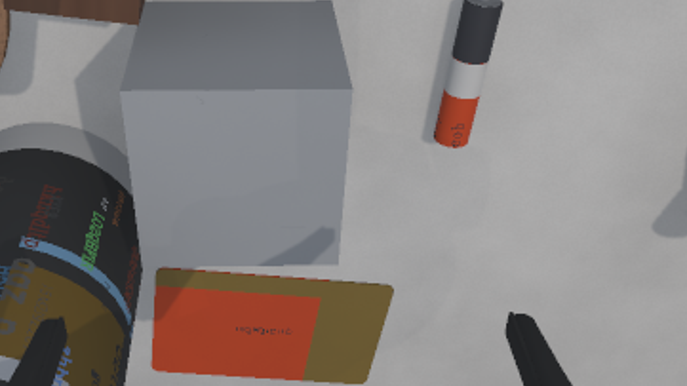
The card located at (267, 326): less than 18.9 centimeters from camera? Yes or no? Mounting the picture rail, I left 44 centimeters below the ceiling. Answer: no
